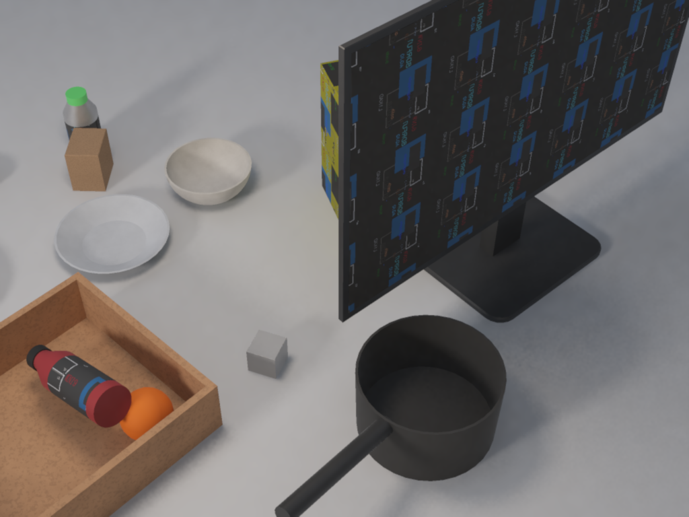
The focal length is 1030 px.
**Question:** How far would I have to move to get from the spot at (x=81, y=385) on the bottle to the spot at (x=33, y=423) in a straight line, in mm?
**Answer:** 118mm.

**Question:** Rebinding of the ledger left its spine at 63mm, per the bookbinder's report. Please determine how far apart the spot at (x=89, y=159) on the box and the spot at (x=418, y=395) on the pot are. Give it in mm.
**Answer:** 588mm.

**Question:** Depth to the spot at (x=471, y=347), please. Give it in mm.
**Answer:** 1219mm.

